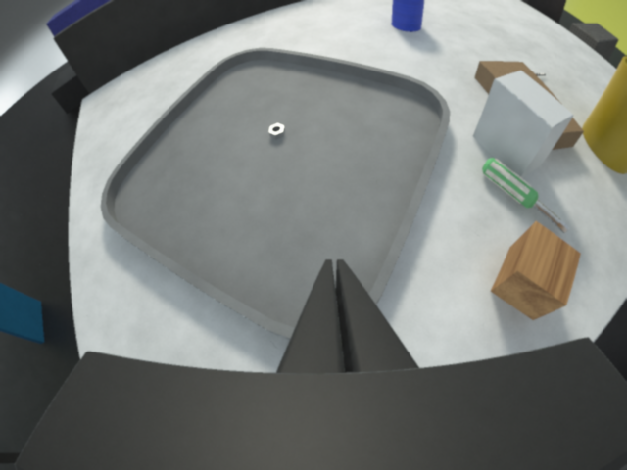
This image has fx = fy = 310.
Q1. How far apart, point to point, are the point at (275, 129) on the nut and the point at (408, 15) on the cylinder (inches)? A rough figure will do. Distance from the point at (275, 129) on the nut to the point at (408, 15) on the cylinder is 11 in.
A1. 11

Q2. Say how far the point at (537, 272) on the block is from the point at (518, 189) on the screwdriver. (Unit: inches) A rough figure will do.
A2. 4

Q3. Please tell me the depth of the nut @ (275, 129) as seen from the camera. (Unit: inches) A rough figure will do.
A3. 12

